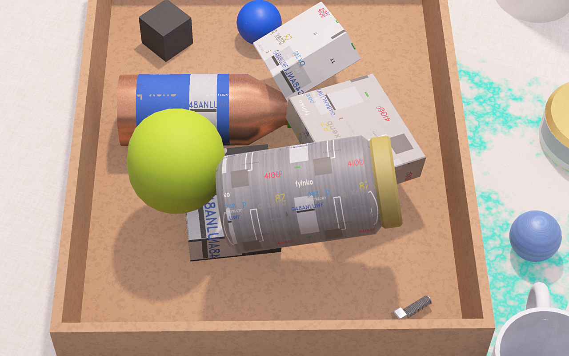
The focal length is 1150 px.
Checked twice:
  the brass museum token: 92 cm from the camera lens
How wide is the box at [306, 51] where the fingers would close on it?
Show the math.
Depth ≈ 91.7 cm
Edges: (270, 72), (343, 28)
Span in pixels = √((343 − 270)² + (72 − 28)²) = 85 px
Real span = depth × span in pixels / focal length = 91.7 × 85 / 1150 = 6.8 cm
